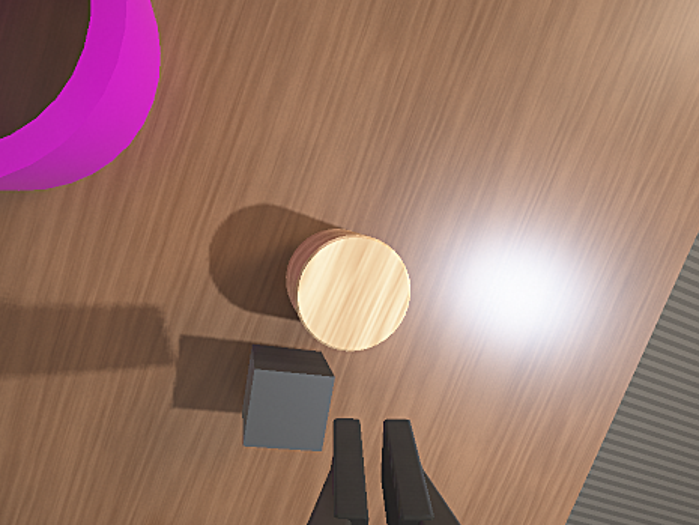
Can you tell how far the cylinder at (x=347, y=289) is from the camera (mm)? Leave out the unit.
148

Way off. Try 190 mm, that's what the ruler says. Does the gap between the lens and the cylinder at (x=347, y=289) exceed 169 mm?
Yes

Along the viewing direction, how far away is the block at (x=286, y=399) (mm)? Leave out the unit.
195

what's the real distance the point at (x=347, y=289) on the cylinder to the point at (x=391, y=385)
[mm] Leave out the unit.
78

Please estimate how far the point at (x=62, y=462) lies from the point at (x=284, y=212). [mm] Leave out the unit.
156

